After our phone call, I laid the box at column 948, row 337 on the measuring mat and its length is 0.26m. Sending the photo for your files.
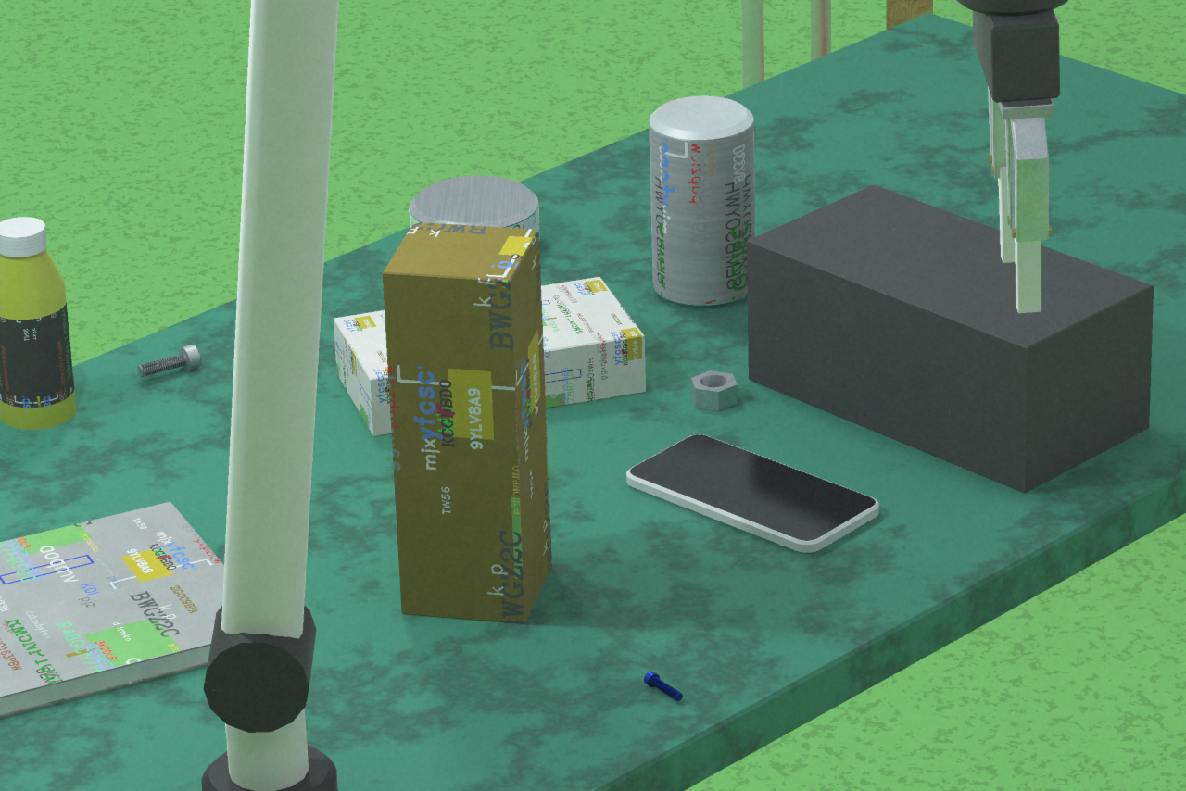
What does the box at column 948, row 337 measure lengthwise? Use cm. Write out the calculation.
Actual span = 26.0 cm (your figure)
So the length is 26.0 cm.
